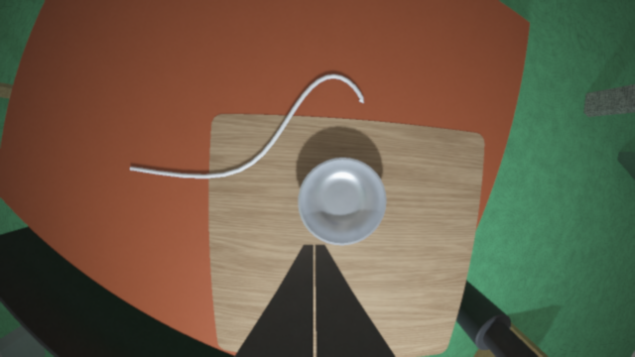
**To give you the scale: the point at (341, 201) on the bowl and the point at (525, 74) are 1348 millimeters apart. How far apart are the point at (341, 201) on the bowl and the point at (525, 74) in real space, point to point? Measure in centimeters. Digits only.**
134.8

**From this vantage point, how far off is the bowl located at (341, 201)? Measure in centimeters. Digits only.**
41.8

